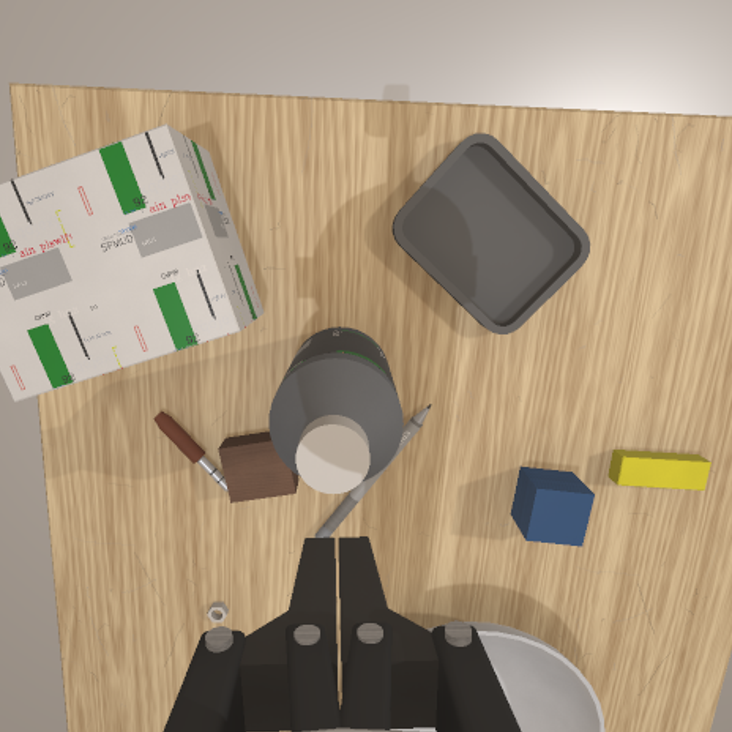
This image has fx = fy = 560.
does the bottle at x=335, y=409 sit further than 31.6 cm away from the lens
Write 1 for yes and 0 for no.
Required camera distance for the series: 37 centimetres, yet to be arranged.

0.

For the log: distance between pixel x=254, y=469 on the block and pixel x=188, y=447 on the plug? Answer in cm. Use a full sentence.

The distance from pixel x=254, y=469 on the block to pixel x=188, y=447 on the plug is 4.9 cm.

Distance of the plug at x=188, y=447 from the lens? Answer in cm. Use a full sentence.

The depth of the plug at x=188, y=447 is 36.9 cm.

